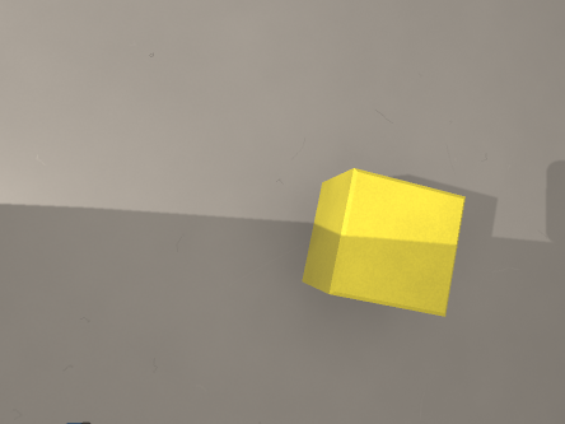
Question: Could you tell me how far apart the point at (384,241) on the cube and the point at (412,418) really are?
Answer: Roughly 9.2 cm.

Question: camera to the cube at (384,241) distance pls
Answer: Roughly 14.1 cm.

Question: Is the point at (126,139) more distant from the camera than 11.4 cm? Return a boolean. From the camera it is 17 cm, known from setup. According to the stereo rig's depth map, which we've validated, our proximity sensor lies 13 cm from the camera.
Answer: True.

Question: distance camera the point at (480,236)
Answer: Roughly 19.5 cm.

